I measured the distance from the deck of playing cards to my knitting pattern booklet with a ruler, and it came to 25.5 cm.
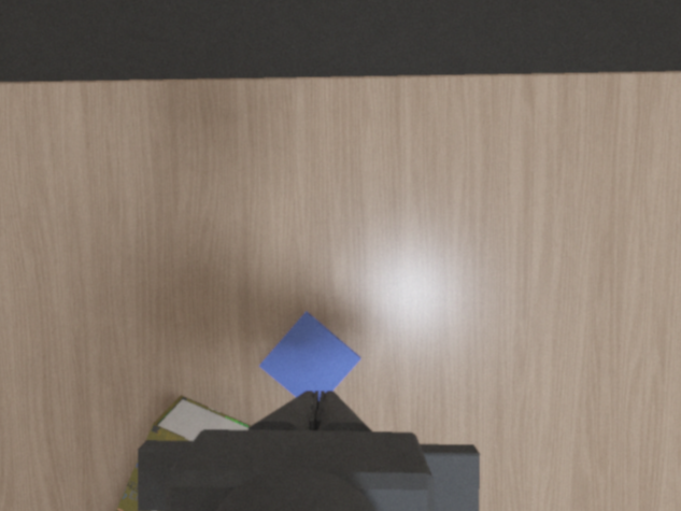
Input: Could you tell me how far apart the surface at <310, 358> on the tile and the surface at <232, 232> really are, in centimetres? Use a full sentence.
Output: A straight line from the surface at <310, 358> on the tile to the surface at <232, 232> would be 9.7 cm long.
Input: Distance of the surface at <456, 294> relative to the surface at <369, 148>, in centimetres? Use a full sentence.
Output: A string stretched from the surface at <369, 148> to the surface at <456, 294> would measure 11.1 cm.
